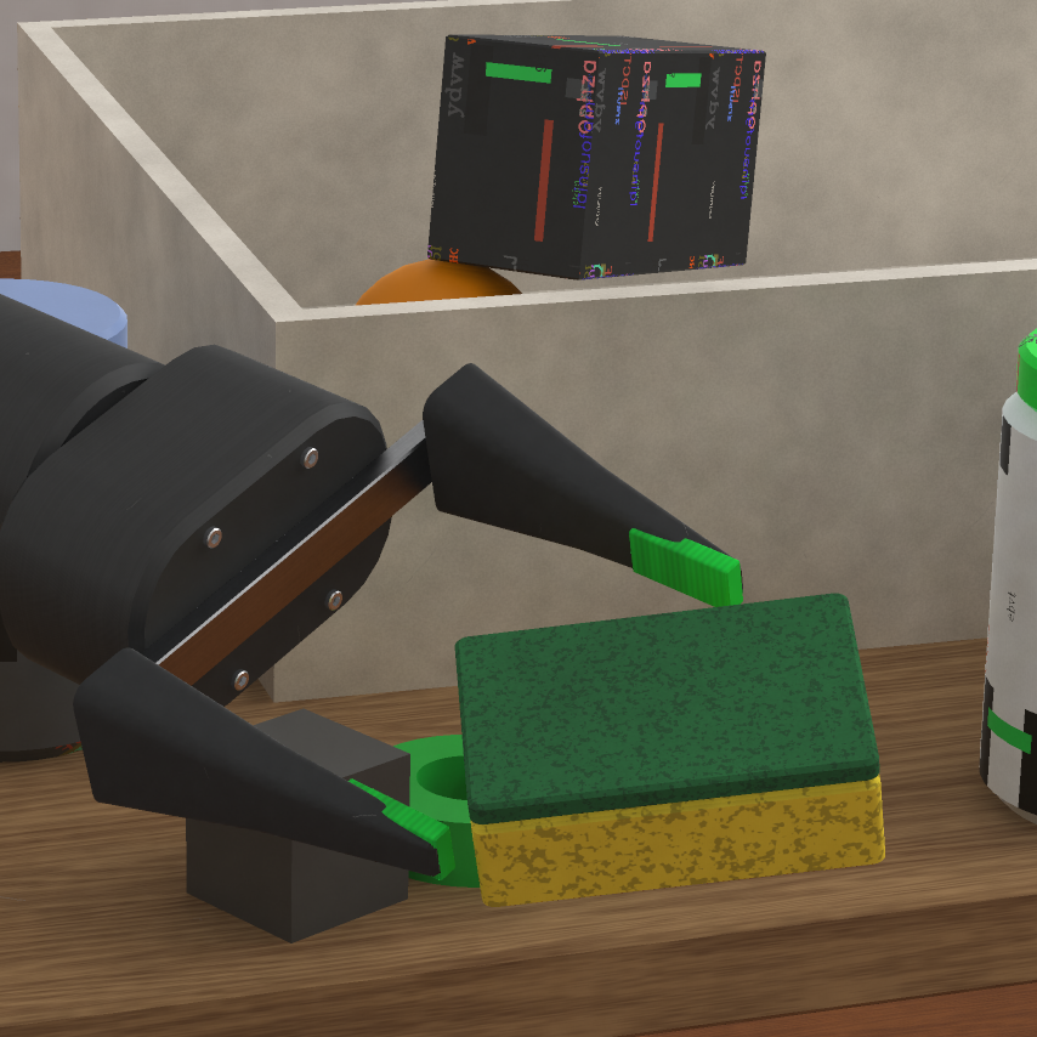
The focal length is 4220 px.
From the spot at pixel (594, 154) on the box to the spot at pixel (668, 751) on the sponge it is 542 mm.
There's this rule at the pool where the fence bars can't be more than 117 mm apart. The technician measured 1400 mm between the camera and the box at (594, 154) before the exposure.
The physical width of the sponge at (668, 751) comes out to 86 mm.
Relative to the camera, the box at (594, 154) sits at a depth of 1400 mm.
